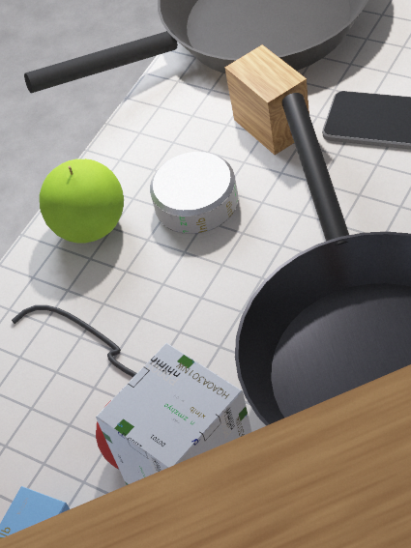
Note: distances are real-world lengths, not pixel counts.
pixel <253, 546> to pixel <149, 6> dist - 2191 millimetres
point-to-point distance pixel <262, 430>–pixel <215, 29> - 747 millimetres
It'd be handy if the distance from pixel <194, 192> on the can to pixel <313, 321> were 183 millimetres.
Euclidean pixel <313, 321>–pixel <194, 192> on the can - 179 millimetres
